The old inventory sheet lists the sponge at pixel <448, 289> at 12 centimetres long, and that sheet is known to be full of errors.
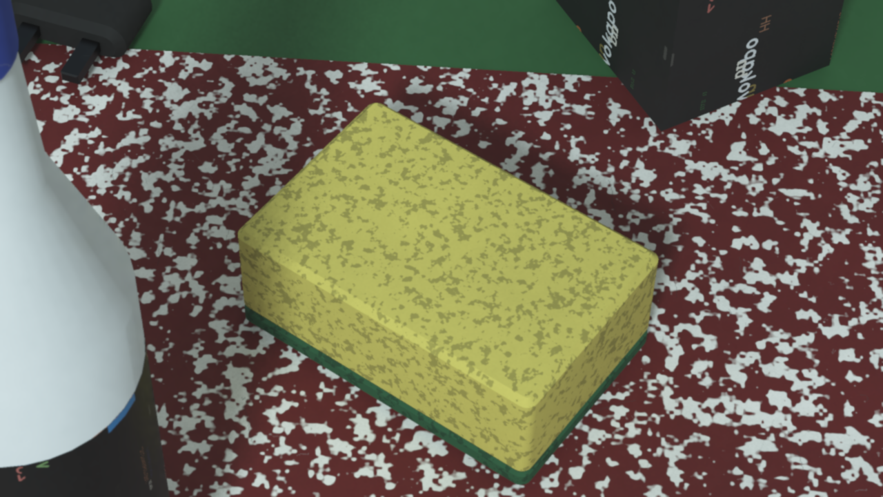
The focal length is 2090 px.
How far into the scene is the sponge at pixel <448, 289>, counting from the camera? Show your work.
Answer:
True span ≈ 11.1 cm
Edge pixels: (285, 185), (610, 384)
Span in pixels = √((610 − 285)² + (384 − 185)²) = 381 px
Depth = focal length × true span ÷ span in pixels = 2090 × 11.1 ÷ 381 = 60.9 cm
